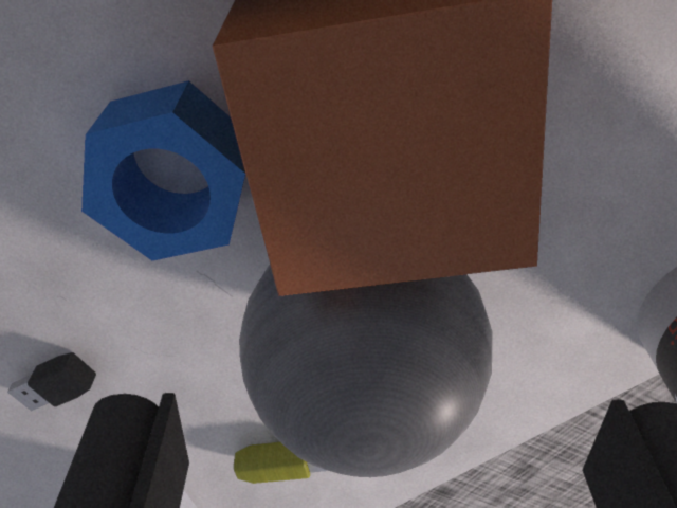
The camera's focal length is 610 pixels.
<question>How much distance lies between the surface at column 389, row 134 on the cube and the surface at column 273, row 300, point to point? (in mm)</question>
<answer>55 mm</answer>
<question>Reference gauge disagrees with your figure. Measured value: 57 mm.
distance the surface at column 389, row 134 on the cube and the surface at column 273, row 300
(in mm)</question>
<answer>57 mm</answer>
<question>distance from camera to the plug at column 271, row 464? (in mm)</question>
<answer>243 mm</answer>
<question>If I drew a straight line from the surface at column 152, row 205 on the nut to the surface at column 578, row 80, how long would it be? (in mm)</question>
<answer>120 mm</answer>
